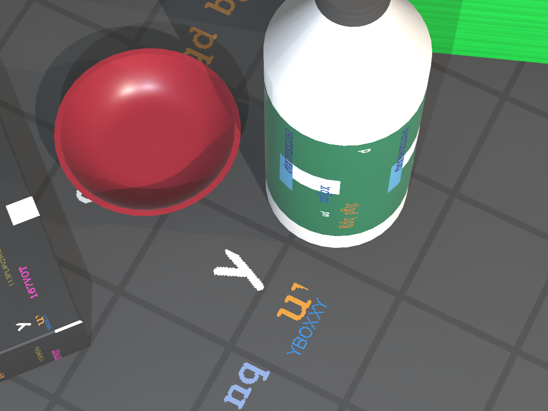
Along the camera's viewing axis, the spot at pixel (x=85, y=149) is 77 centimetres out.
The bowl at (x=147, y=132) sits 77.9 centimetres from the camera.
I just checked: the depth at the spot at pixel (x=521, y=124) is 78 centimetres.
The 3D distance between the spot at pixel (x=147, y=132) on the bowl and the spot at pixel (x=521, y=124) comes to 18.4 centimetres.
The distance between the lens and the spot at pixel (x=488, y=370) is 73 centimetres.
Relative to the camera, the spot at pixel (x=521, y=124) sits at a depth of 78 centimetres.
